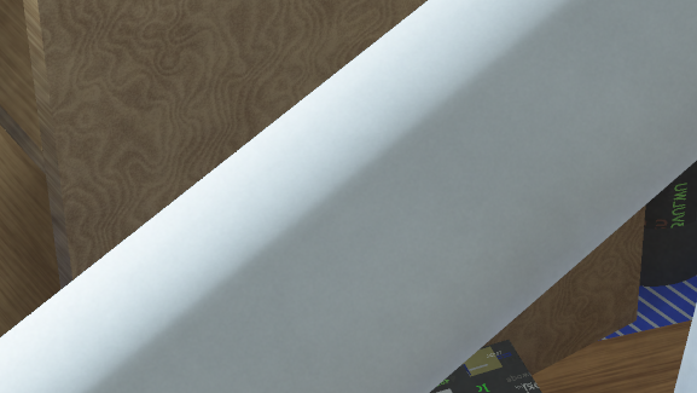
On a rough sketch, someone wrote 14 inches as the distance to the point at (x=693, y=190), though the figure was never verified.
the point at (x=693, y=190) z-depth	49 inches
